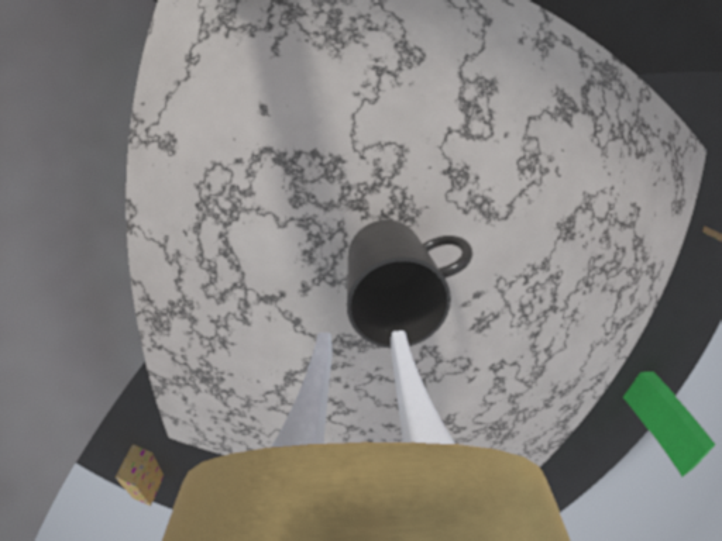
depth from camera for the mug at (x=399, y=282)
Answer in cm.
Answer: 33.8cm
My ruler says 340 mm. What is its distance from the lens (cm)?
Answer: 34cm
